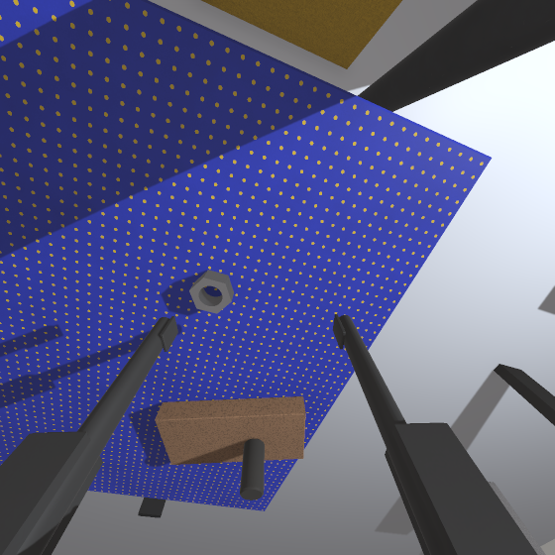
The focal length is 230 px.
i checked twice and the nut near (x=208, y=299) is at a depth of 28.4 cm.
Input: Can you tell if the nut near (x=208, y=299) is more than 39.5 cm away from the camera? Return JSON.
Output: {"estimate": false}
